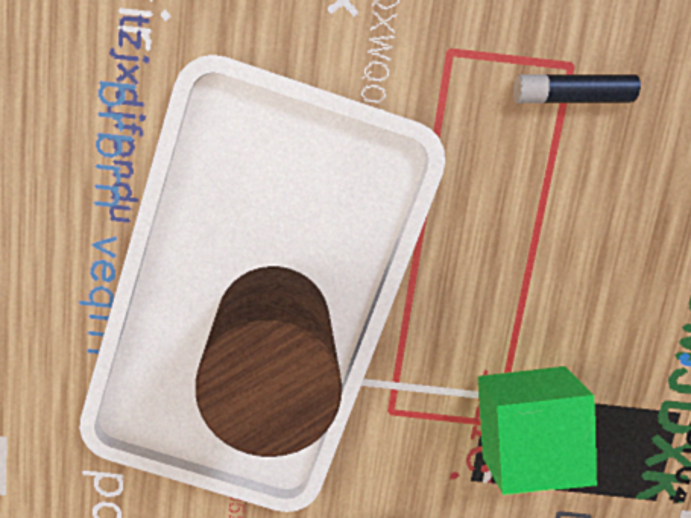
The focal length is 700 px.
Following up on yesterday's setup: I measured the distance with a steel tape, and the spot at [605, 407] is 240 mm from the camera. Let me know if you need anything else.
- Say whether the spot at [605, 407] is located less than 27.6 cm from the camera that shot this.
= Yep
